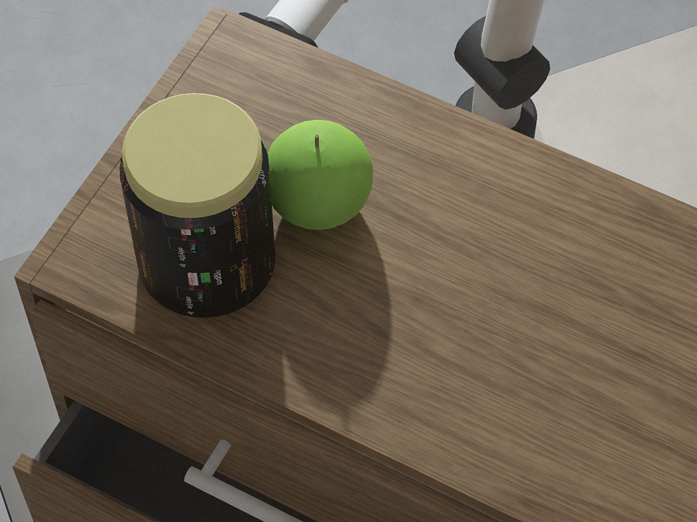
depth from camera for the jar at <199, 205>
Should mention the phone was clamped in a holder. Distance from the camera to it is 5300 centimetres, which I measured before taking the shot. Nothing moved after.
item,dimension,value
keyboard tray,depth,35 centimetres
About 100.2 centimetres, going by the photo. Is 5300 centimetres a typo?
